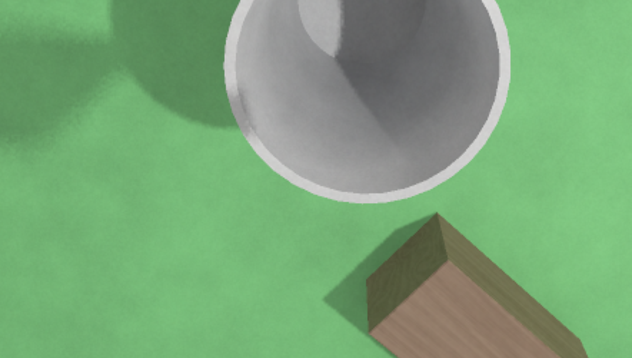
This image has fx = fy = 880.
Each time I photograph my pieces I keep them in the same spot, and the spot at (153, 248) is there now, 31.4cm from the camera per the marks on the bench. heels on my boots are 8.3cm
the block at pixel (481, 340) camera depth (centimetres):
28.2
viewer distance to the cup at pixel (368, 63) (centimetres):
28.3
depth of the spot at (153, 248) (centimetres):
31.4
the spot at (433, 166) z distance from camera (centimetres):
21
